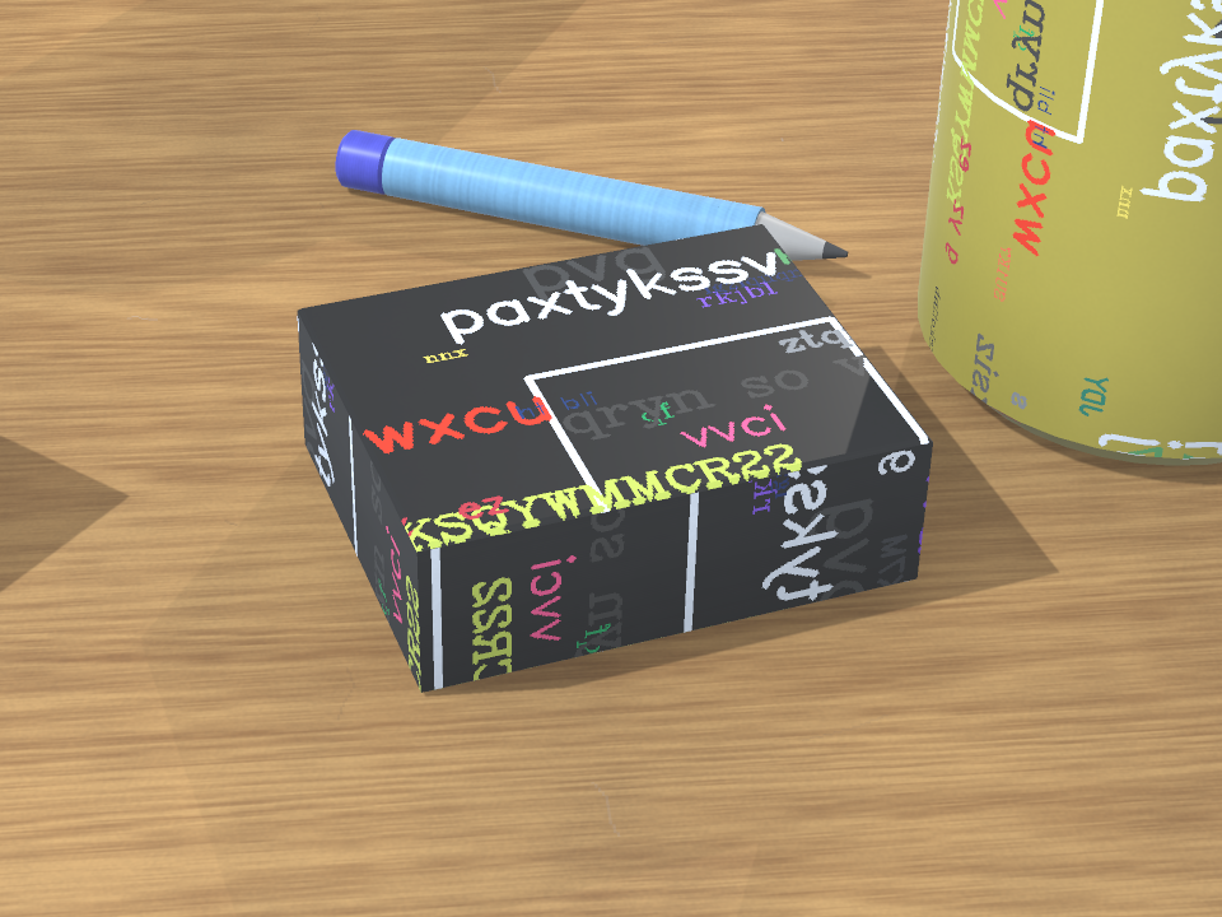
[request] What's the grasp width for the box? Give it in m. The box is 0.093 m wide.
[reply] 0.093 m.
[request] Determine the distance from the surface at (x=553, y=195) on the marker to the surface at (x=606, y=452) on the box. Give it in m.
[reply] 0.112 m.
